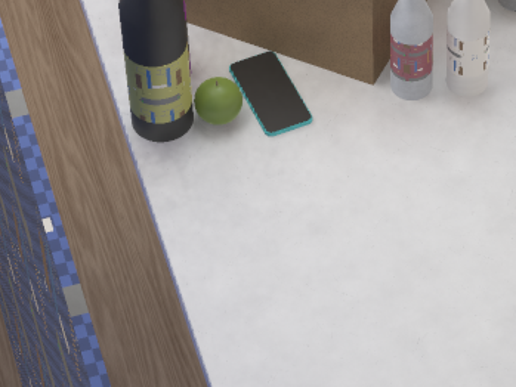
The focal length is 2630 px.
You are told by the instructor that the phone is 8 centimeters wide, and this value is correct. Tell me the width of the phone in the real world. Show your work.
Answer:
True size ≈ 8.0 cm (given)
So the width is 8.0 cm.
